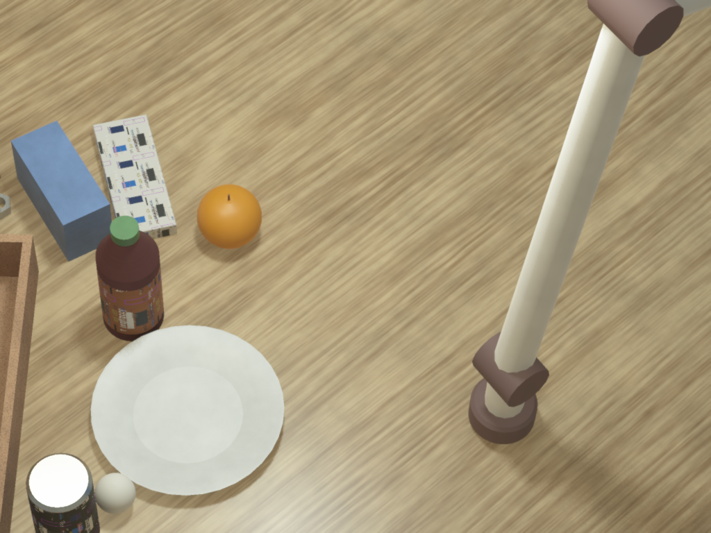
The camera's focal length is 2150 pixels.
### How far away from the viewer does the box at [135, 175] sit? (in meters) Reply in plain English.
In camera coordinates, the box at [135, 175] has a depth of 2.46 metres.

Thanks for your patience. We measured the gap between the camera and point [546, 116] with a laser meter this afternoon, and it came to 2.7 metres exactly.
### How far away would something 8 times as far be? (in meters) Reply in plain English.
That comes to 21.6 metres.

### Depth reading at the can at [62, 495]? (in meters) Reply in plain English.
The can at [62, 495] has a depth from the camera of 2.26 metres.

